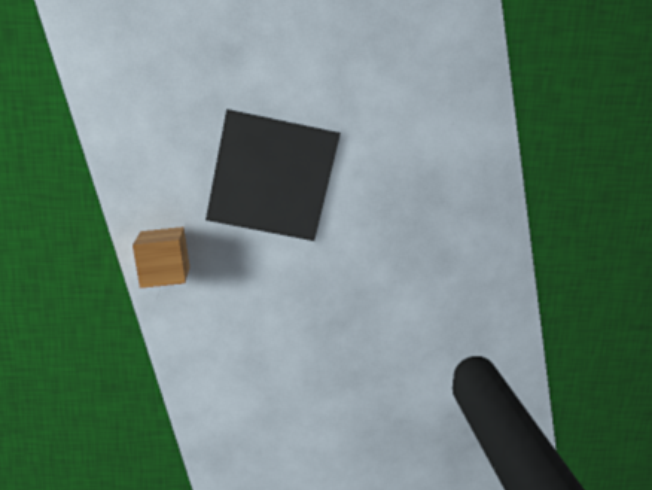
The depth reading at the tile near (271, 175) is 38 cm.
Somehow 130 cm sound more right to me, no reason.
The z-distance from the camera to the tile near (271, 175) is 38 cm.
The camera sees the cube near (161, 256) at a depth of 36 cm.
